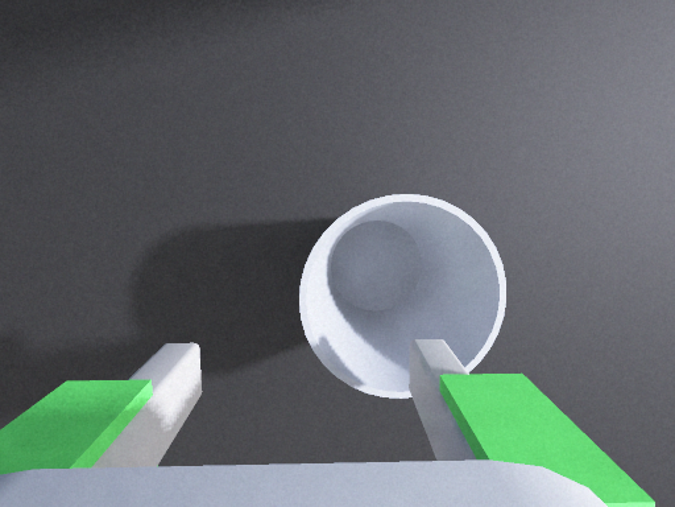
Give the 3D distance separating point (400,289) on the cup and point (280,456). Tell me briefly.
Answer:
About 0.14 m.
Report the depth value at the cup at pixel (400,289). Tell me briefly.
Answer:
Maybe 0.27 m.
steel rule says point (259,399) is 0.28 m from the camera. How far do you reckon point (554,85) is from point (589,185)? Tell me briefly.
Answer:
Straight line: 0.07 m.
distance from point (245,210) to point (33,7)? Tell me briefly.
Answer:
Straight line: 0.16 m.
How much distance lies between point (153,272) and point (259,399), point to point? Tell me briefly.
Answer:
0.1 m
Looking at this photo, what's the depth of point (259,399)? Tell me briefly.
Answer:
0.28 m.
